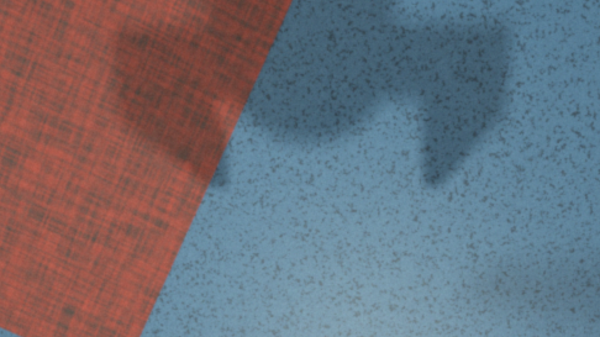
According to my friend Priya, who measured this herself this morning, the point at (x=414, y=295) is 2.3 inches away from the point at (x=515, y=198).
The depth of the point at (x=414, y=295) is 7.8 inches.
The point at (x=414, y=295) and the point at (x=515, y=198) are 2.3 inches apart.
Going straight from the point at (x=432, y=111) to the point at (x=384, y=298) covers 3.2 inches.
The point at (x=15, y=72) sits 7.5 inches from the camera.
